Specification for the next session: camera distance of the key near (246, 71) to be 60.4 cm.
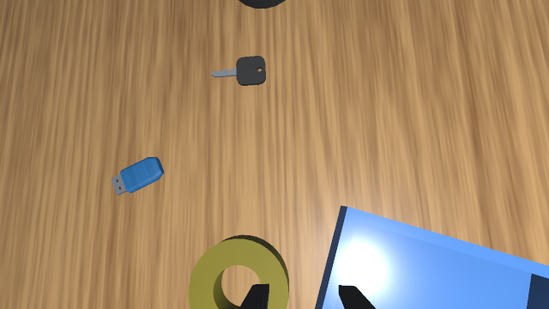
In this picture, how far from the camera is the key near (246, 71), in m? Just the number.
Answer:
0.208
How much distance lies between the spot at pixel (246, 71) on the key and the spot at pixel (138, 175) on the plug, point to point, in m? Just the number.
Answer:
0.115
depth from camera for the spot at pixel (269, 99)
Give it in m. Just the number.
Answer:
0.206
